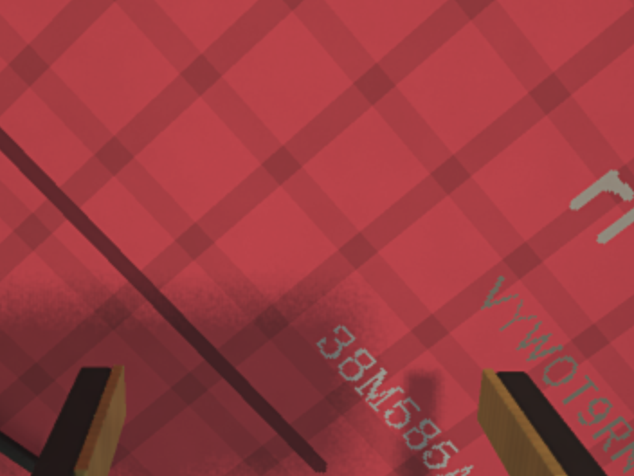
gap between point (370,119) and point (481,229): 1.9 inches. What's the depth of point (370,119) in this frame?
Approximately 8.5 inches
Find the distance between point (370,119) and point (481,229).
1.9 inches
